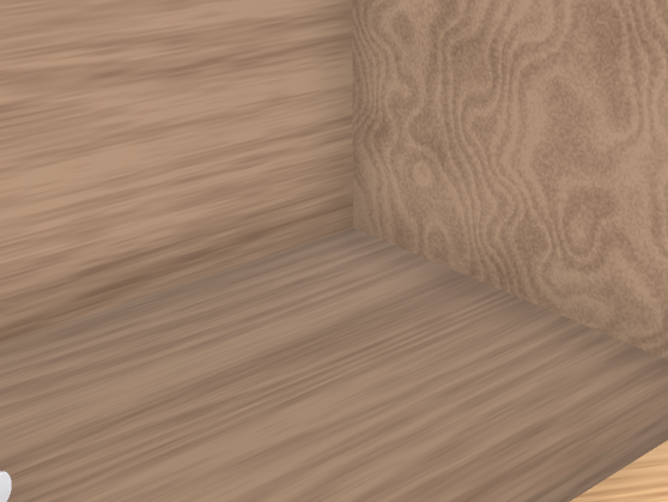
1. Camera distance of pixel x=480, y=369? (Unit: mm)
513 mm
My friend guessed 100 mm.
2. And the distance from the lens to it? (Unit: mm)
513 mm
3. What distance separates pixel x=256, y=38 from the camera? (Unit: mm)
591 mm
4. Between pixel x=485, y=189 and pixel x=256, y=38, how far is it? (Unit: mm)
145 mm
